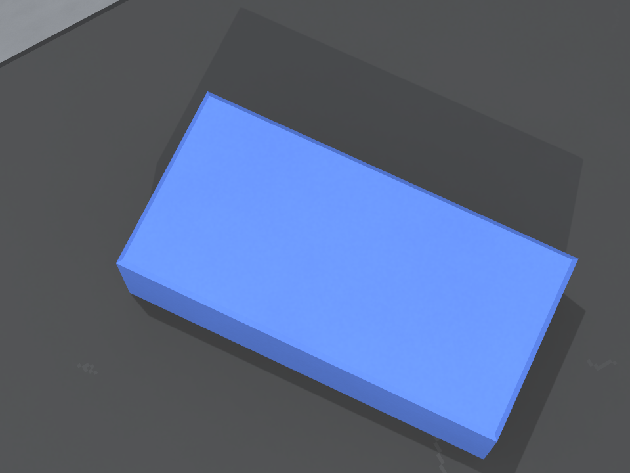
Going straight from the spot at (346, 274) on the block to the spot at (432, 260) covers 17 mm.
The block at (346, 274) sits 296 mm from the camera.
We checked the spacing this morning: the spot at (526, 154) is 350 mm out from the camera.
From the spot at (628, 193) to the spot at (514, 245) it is 45 mm.
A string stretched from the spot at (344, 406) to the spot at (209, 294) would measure 43 mm.
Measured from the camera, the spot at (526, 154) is 350 mm away.
